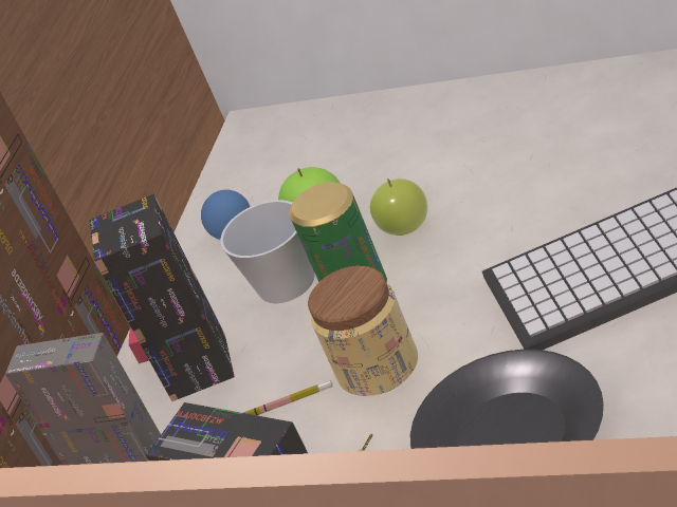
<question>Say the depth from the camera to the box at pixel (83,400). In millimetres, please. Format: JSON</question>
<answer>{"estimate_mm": 1444}</answer>
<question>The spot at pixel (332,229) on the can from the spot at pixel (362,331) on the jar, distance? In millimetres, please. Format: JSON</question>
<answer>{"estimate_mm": 135}</answer>
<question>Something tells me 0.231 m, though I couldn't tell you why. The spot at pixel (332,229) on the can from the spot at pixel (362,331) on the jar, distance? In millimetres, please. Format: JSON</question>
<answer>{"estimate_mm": 135}</answer>
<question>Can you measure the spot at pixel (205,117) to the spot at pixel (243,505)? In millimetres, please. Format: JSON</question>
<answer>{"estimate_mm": 2920}</answer>
